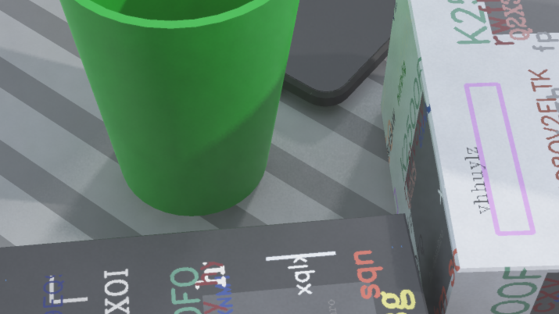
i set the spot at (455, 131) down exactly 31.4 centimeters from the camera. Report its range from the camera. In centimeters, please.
31.4 centimeters
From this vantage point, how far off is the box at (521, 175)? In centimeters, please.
30.4 centimeters
